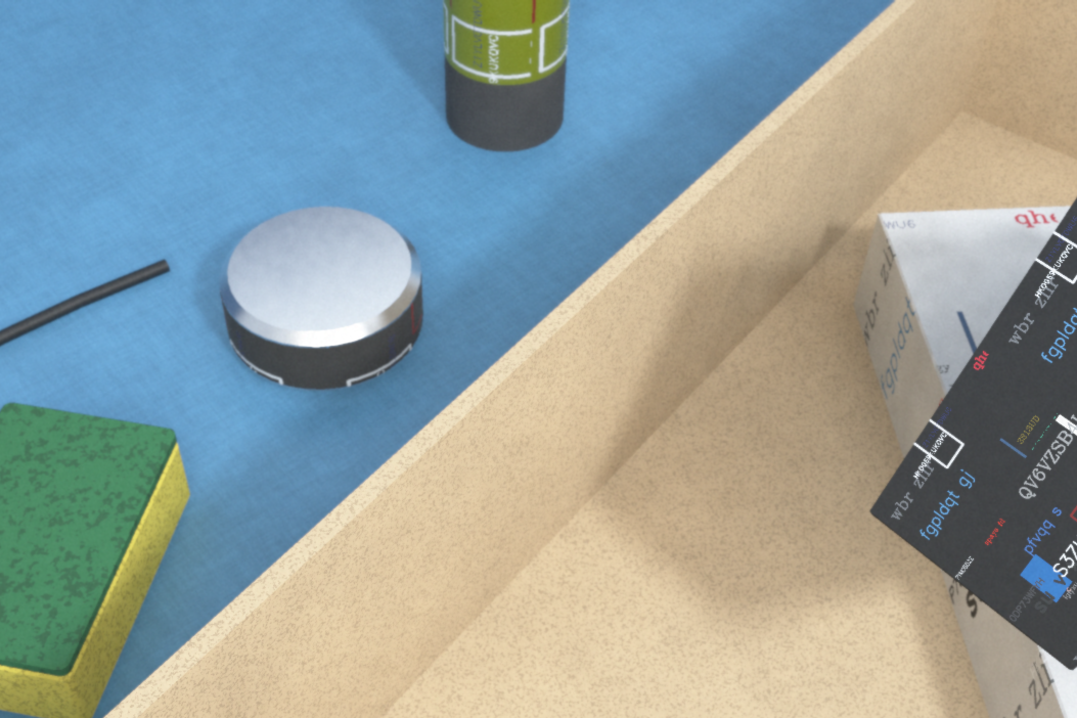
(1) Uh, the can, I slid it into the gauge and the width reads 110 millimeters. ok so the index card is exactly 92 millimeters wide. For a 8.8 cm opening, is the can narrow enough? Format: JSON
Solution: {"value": false}
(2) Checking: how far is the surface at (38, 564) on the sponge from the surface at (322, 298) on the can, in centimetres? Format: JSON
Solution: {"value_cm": 21.7}
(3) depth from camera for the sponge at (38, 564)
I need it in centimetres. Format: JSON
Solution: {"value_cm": 66.1}
